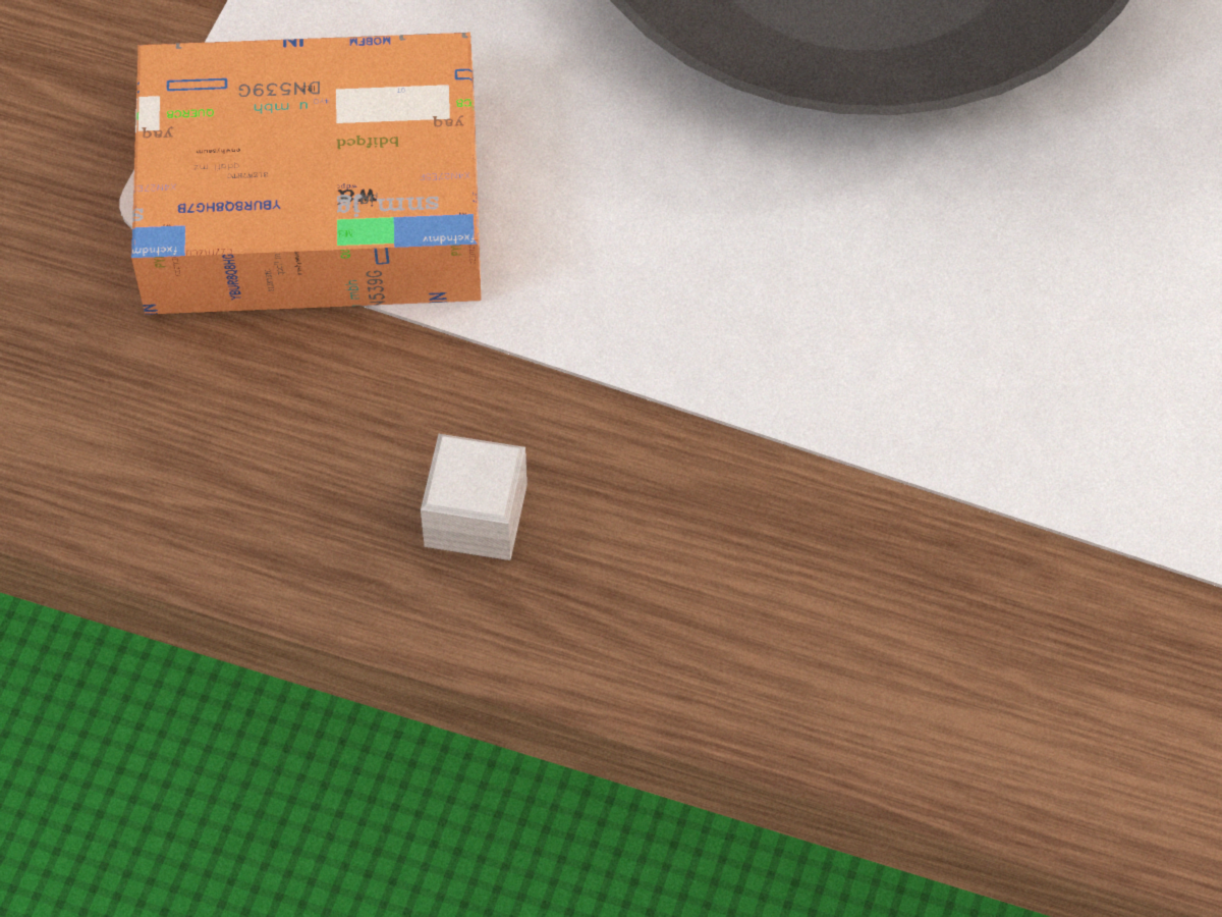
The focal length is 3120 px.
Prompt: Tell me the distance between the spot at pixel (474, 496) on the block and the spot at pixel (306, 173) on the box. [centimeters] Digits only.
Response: 9.9

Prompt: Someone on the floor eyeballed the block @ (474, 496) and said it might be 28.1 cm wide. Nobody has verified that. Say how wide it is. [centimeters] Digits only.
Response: 2.3

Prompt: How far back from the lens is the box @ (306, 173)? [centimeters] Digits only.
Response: 78.5

